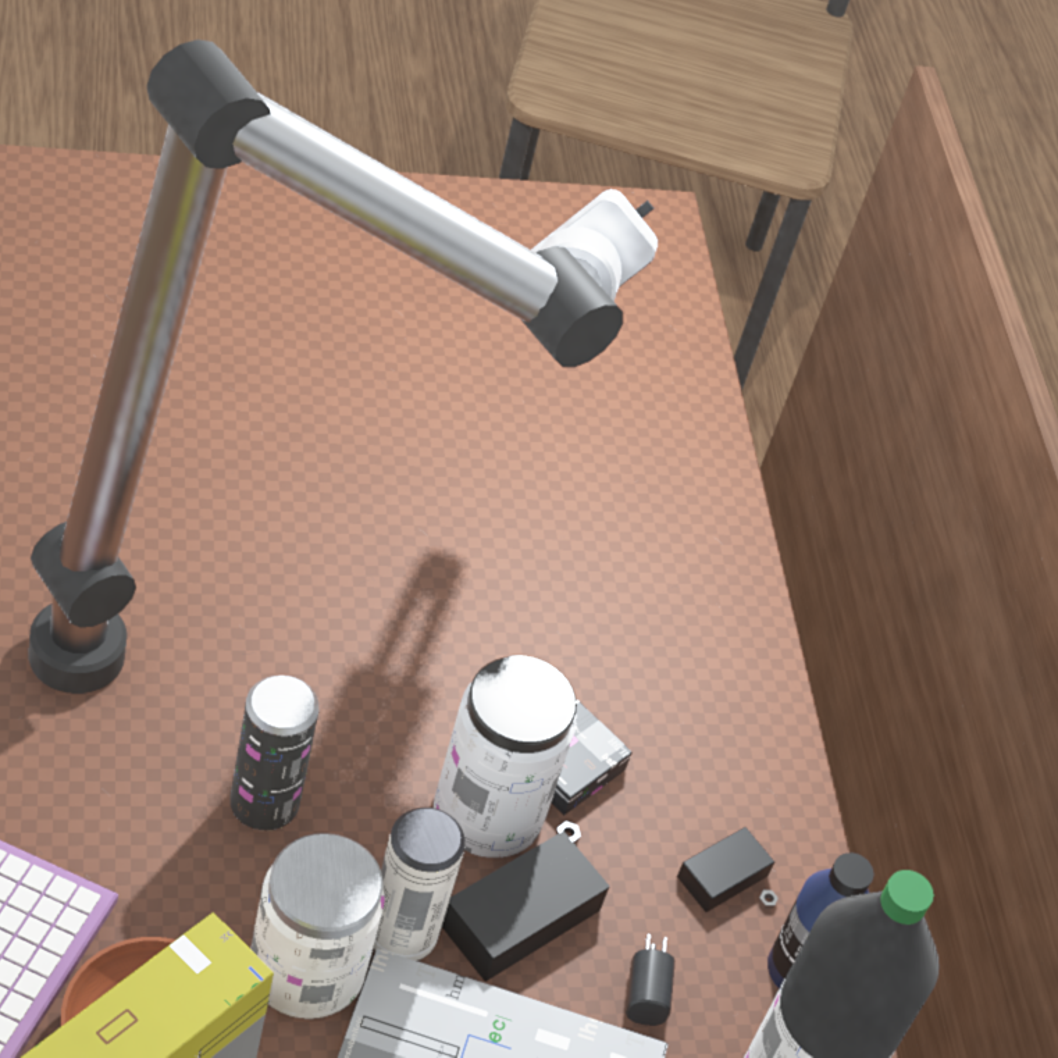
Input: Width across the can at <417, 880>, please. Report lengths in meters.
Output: About 0.05 m.
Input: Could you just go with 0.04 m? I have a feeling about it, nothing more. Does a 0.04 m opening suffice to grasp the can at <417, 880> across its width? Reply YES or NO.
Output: NO.
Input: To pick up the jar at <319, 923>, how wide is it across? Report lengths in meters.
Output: About 0.08 m.
